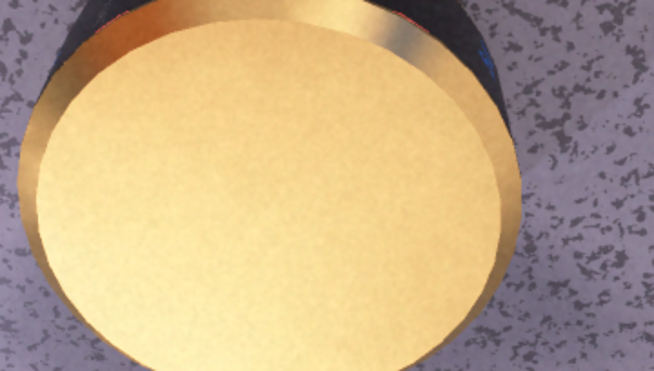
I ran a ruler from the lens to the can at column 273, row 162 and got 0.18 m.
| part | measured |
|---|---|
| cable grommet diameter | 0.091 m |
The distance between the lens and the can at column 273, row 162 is 0.18 m.
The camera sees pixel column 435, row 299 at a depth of 0.19 m.
